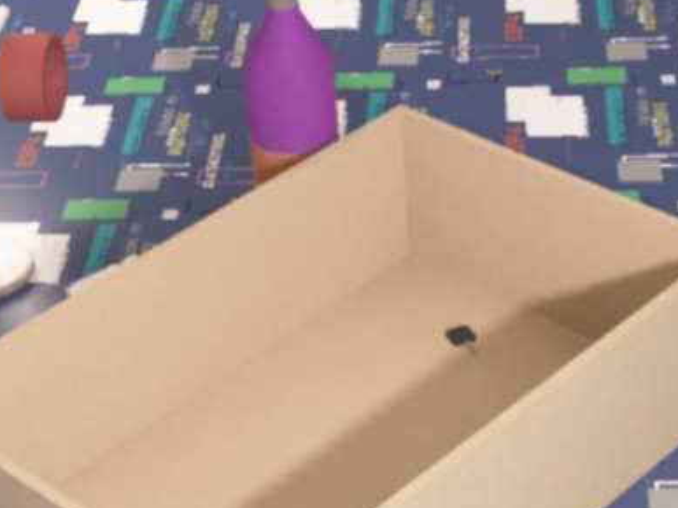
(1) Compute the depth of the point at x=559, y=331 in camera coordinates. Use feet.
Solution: 6.3 feet
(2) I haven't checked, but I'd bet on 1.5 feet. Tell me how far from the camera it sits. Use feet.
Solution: 6.3 feet
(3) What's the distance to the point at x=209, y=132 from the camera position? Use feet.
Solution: 7.5 feet
